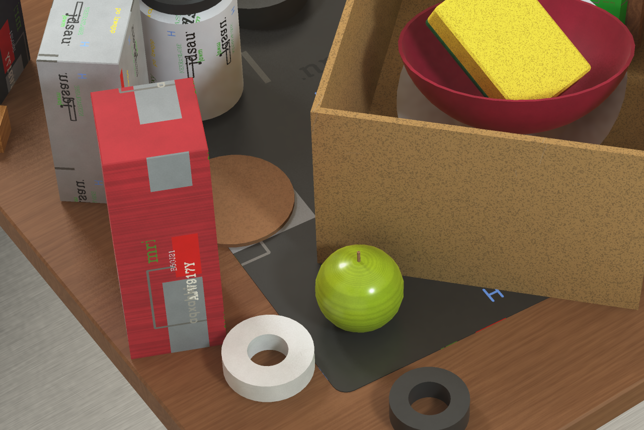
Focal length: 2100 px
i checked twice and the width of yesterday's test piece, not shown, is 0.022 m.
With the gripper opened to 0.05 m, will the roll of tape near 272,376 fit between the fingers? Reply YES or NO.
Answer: NO
